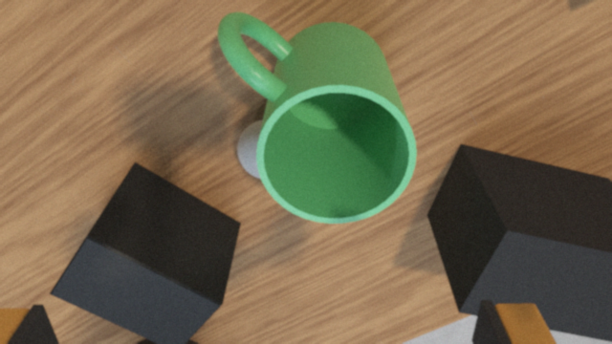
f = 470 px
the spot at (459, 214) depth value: 282 mm
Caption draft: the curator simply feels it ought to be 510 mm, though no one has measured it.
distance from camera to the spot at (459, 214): 282 mm
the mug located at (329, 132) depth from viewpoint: 290 mm
